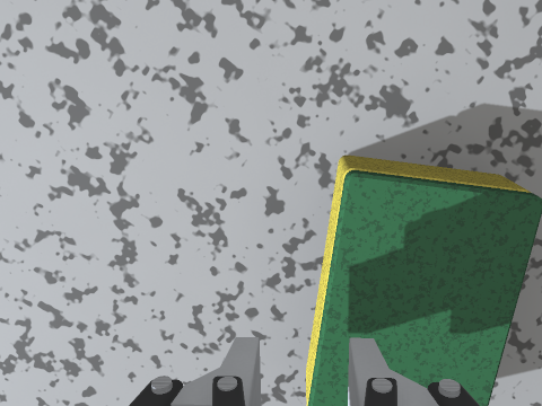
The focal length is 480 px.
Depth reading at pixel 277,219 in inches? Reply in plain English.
Close to 7.1 in.

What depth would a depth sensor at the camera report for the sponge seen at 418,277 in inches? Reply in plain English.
Somewhere near 5.9 in.

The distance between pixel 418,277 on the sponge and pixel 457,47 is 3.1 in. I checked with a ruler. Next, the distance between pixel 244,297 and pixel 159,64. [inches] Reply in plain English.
3.7 in

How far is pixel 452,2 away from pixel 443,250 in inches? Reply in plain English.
Straight line: 3.2 in.

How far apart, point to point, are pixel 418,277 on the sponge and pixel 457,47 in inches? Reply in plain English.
You said it's 3.1 in.

